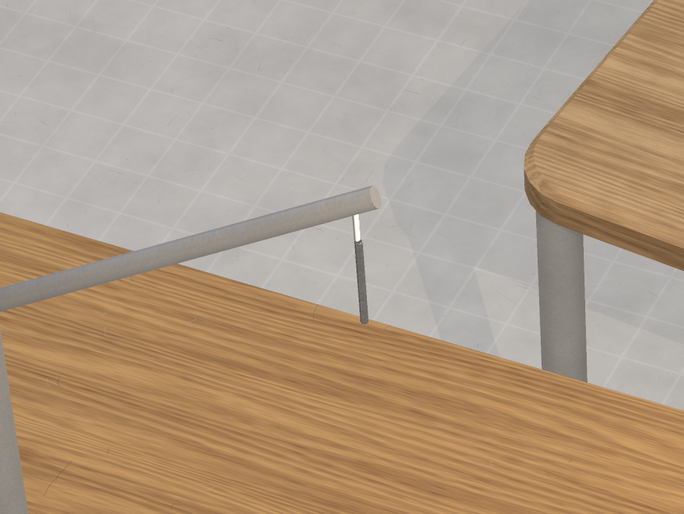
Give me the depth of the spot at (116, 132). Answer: I'd estimate 3.34 m.
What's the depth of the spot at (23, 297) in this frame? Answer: It's about 1.63 m away.
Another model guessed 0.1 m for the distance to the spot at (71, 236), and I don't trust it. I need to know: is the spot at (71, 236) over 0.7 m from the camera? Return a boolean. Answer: True
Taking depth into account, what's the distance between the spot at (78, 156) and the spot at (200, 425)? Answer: roughly 1.33 m
